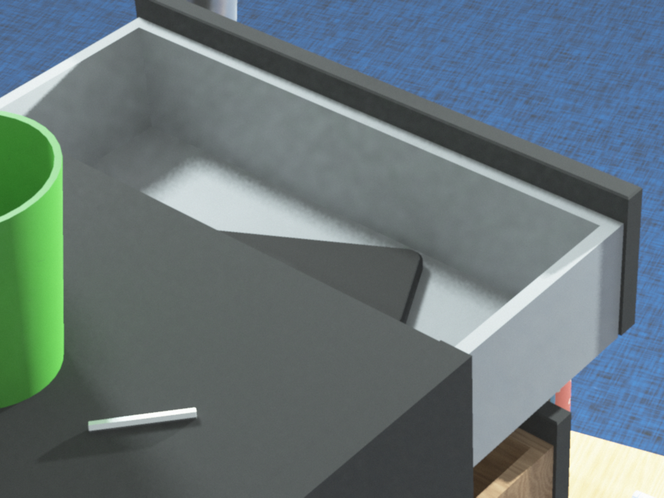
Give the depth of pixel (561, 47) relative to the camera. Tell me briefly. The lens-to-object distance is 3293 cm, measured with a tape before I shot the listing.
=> 3293 cm can't be right. It looks like about 3293mm.
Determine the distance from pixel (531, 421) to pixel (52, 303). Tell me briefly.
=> Somewhere around 288mm.
